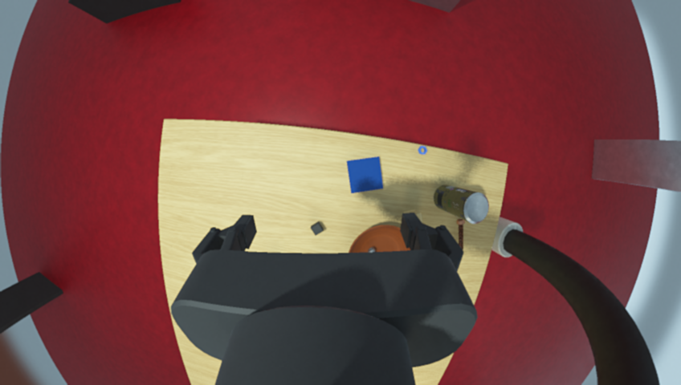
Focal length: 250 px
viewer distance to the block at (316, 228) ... 47 cm
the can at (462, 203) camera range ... 37.2 cm
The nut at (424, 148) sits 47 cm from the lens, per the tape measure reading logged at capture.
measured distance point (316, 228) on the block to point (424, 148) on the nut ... 26.5 cm
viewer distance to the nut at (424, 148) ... 47 cm
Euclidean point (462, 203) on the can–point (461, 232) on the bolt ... 15.2 cm
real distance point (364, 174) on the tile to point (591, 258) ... 236 cm
